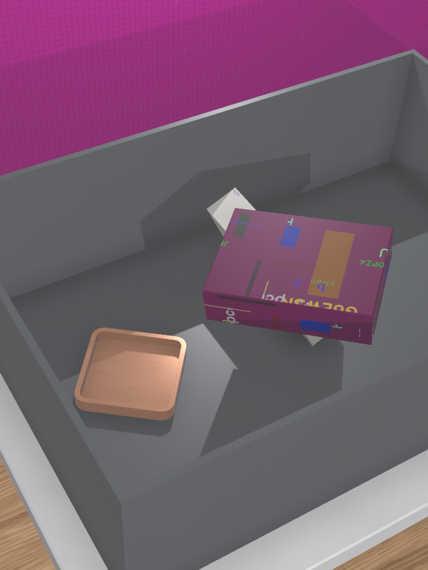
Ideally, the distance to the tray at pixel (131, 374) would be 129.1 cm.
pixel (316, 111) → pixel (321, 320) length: 34.2 cm.
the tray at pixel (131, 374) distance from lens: 97.3 cm.
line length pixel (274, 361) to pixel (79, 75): 60.5 cm.
